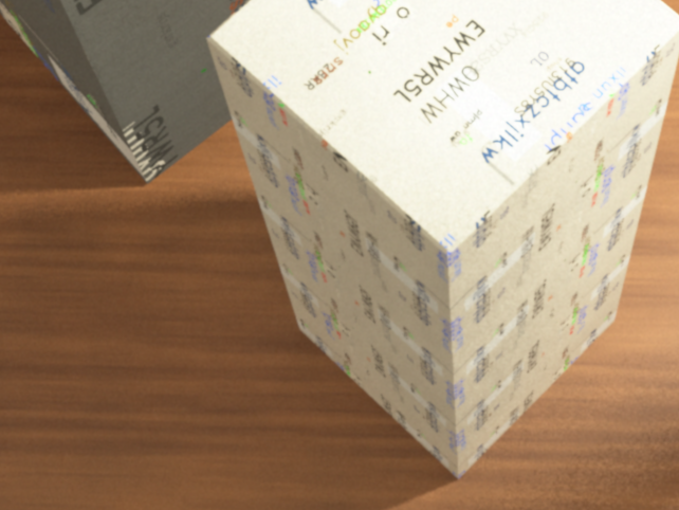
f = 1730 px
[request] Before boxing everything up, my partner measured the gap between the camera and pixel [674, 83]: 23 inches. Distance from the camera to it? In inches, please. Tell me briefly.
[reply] The camera is 23 inches from pixel [674, 83].
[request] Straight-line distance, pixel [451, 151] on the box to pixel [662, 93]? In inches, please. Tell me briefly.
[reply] Straight line: 2.5 inches.
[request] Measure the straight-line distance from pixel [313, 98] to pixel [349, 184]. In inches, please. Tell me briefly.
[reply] Straight line: 0.8 inches.
